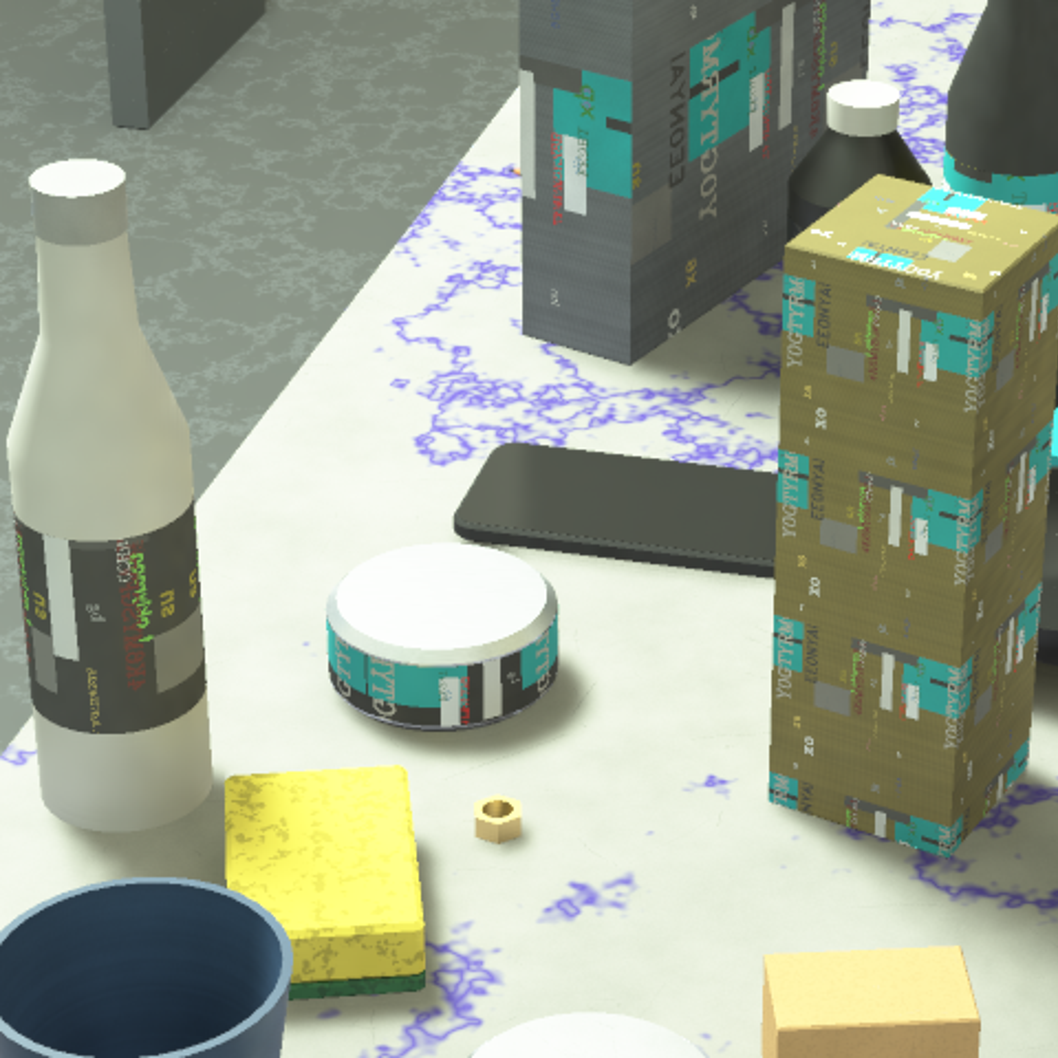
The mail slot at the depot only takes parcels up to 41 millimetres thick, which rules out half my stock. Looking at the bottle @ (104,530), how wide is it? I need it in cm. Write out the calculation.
Depth ≈ 111.1 cm
Opposite edges: (14, 503), (192, 487)
Span in the image = sqrt((192 - 14)^2 + (503 - 487)^2) = 179 px
Focal length ≈ 3360 px
Physical span = depth * span in the image / focal length = 111.1 * 179 / 3360 = 5.9 cm
